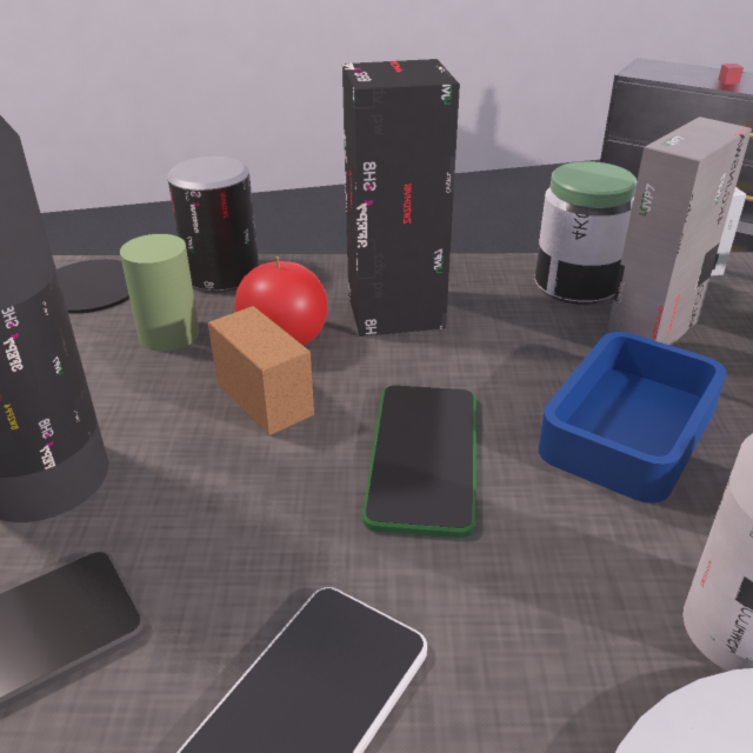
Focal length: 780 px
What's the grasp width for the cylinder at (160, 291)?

51 millimeters

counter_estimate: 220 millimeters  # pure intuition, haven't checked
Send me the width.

51 millimeters

